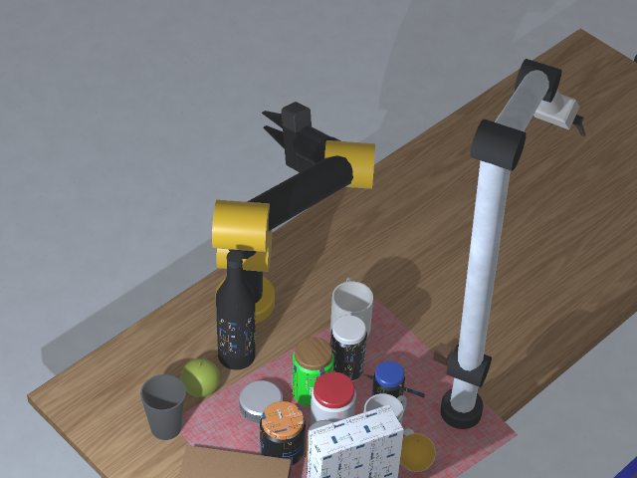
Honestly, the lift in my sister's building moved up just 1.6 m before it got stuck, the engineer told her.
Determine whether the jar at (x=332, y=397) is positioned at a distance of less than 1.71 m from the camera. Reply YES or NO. NO
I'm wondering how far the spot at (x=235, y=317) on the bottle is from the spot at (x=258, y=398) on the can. Roughly 0.17 m
